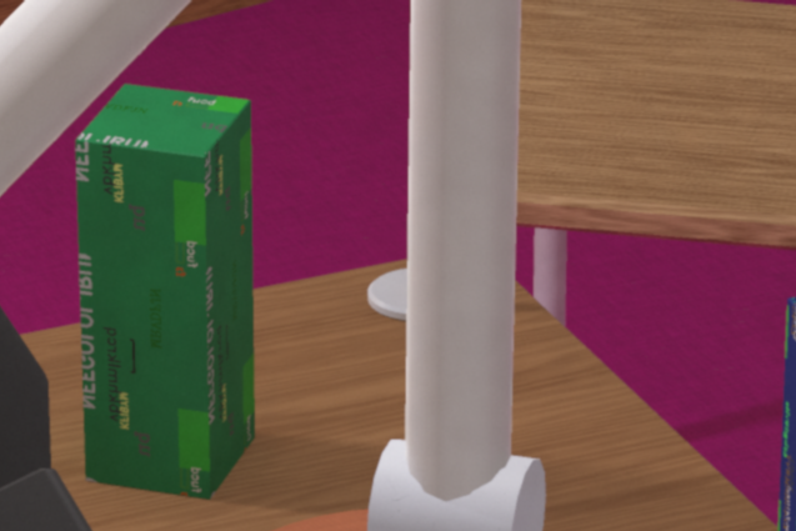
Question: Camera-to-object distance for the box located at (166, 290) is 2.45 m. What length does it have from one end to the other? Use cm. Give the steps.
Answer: Depth ≈ 245.0 cm, as given
Edges: (162, 88), (167, 492)
Size in pixels = √((167 − 162)² + (492 − 88)²) = 404 px
Focal length ≈ 5390 px
Actual size = depth × size in pixels / focal length = 245.0 × 404 / 5390 = 18.4 cm
